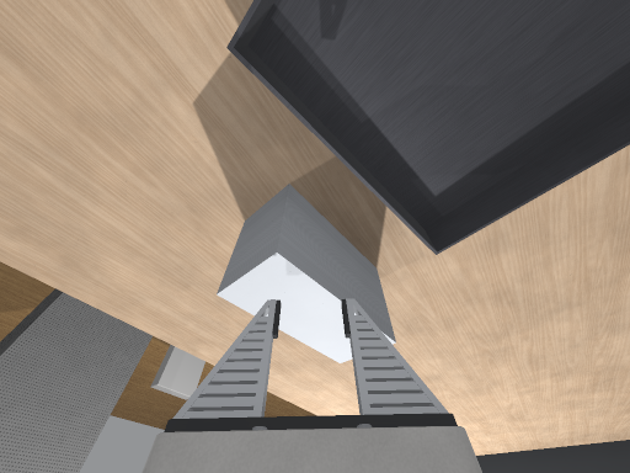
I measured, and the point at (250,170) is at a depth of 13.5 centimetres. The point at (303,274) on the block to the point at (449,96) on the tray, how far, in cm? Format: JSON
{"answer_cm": 10.2}
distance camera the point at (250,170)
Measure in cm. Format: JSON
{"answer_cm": 13.5}
